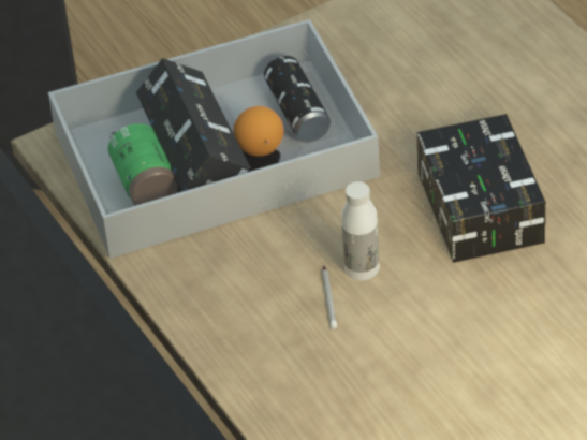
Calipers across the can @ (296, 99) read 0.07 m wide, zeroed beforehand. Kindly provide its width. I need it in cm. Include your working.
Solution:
Physical span = 7.0 cm (given)
So the width is 7.0 cm.
